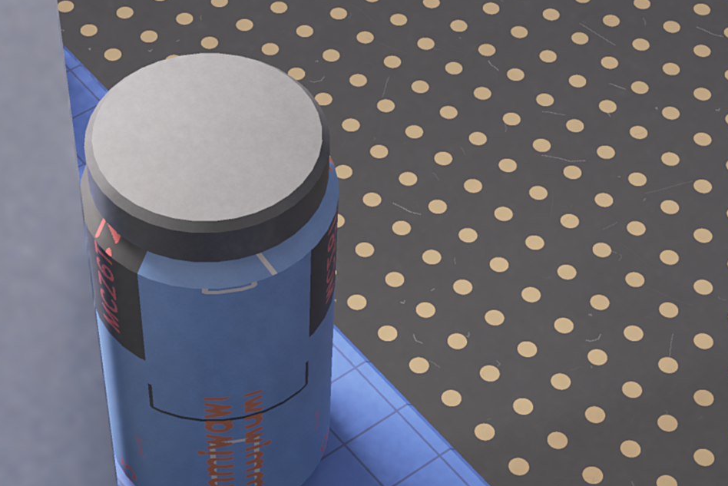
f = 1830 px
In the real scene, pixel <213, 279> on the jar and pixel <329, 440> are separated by 4.8 inches, point to point.
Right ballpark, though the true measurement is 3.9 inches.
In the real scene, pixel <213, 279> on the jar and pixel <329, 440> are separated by 3.9 inches, point to point.
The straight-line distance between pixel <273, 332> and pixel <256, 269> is 0.8 inches.
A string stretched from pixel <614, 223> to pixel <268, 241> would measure 41.3 inches.
